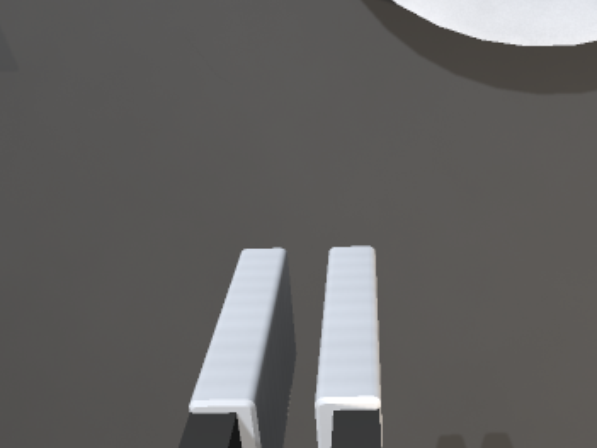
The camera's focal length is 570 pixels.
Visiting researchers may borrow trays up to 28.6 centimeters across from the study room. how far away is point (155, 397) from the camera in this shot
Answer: 22.9 centimeters
